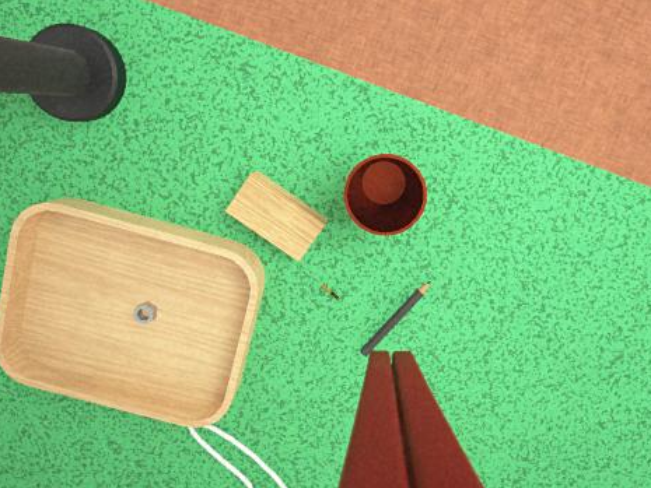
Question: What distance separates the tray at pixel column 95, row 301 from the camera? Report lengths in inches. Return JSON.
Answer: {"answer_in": 21.1}

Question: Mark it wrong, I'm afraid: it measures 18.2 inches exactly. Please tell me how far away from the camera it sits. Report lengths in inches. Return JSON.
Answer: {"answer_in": 18.2}

